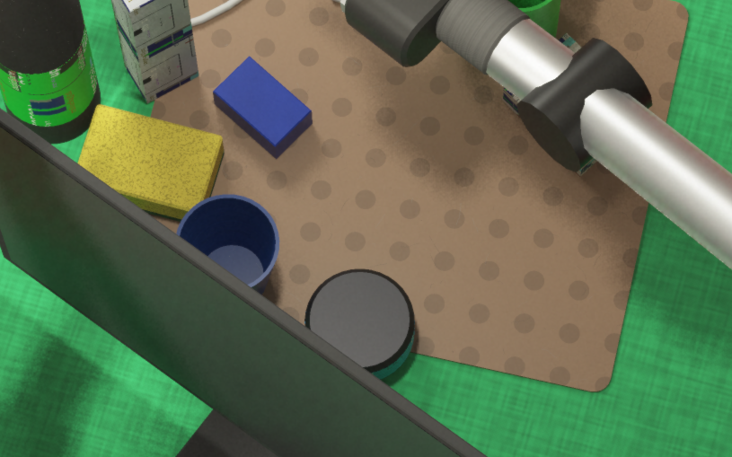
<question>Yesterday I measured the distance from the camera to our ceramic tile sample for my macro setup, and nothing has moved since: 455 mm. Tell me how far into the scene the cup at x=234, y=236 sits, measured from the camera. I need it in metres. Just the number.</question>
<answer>2.51</answer>
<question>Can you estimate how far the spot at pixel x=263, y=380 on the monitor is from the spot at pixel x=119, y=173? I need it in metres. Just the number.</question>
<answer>0.36</answer>
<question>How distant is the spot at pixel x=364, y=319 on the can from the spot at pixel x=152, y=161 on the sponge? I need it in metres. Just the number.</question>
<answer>0.21</answer>
